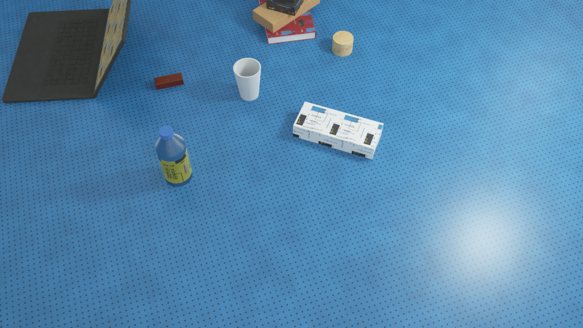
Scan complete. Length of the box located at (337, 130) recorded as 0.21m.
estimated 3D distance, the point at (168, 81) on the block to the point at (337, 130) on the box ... 0.48m
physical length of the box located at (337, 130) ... 0.21m
